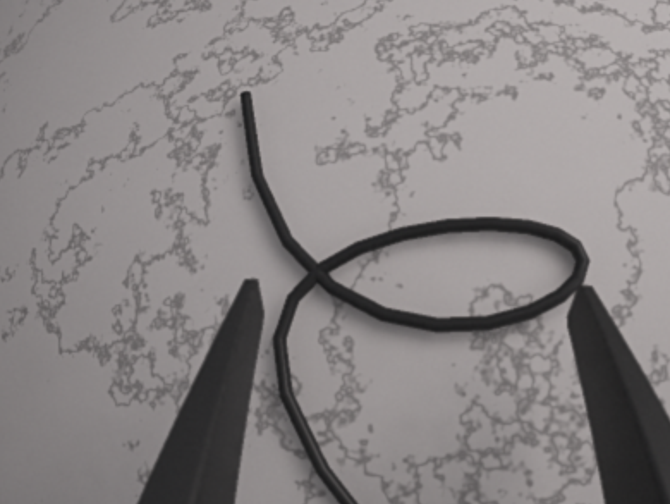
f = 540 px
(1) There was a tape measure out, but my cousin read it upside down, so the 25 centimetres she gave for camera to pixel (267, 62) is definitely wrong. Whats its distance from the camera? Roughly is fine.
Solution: 21 centimetres.
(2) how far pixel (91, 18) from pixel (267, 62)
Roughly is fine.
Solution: 13 centimetres.
